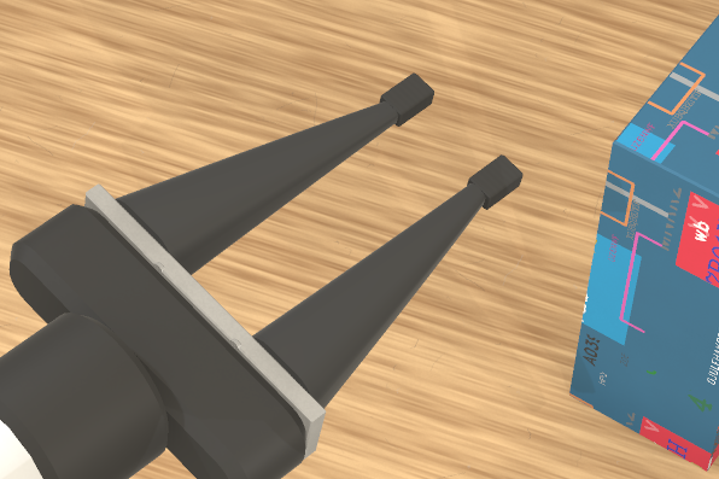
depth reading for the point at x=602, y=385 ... 1058 mm
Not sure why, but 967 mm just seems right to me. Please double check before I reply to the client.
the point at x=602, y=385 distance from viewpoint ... 1058 mm
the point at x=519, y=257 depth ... 1119 mm
